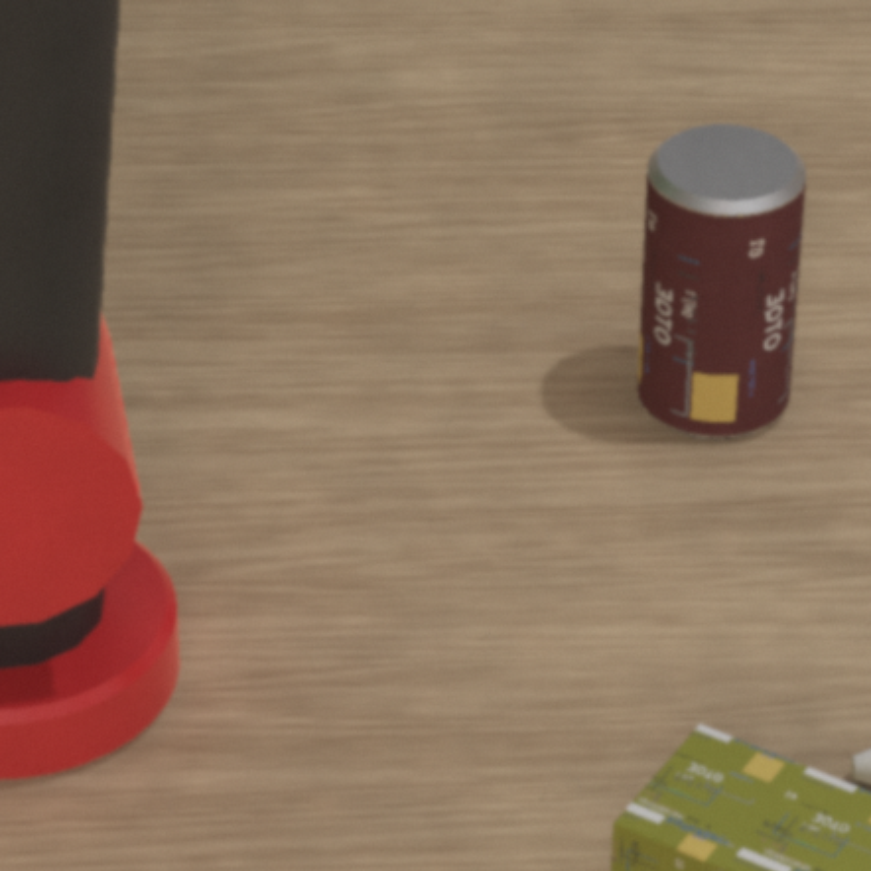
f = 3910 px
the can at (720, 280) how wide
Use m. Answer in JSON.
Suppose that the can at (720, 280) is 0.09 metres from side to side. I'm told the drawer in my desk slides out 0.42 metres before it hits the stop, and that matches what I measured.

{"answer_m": 0.09}

